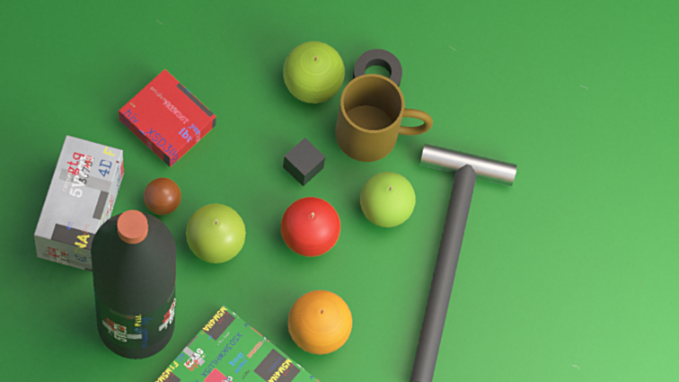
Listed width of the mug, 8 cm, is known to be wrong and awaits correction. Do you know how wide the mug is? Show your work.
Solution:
Depth ≈ 257.5 cm
Opposite edges: (344, 153), (401, 92)
Span in pixels = √((401 − 344)² + (153 − 92)²) = 83 px
Focal length ≈ 2230 px
True span = depth × span in pixels / focal length = 257.5 × 83 / 2230 = 9.6 cm
